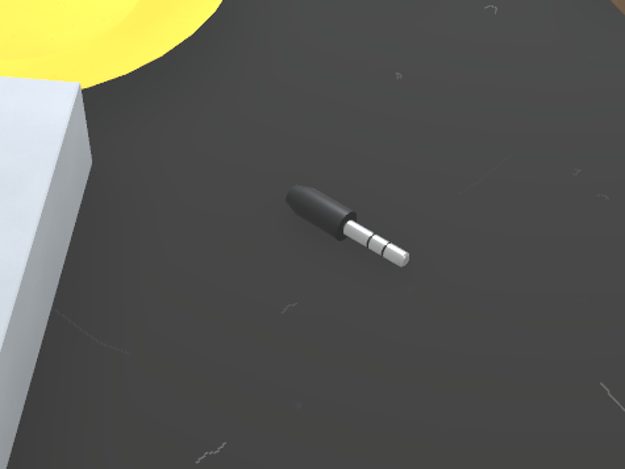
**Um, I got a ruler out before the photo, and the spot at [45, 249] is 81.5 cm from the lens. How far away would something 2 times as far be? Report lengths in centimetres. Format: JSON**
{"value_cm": 163}

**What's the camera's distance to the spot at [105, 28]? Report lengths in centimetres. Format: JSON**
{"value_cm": 94.2}

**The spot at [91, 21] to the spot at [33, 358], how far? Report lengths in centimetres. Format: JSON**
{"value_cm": 20.1}

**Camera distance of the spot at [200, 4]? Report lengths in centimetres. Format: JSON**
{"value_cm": 92.9}

